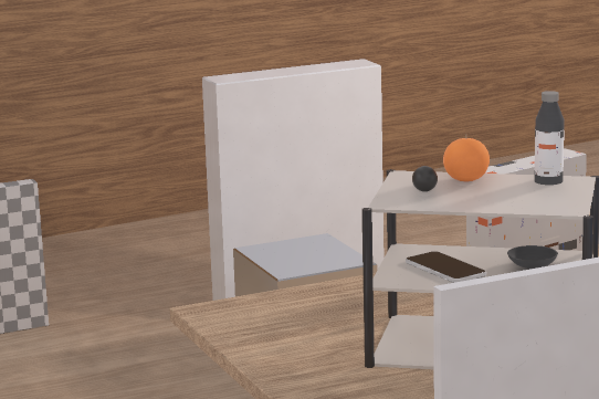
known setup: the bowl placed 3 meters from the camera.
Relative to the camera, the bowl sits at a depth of 3 meters.
